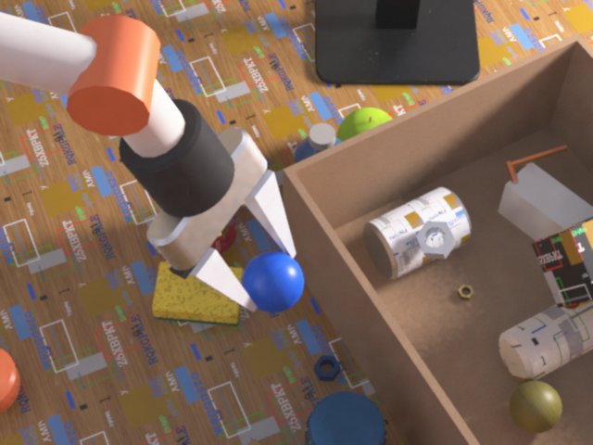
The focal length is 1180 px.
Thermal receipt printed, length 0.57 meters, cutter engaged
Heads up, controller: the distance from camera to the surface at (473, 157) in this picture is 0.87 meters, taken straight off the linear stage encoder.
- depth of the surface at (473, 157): 0.87 meters
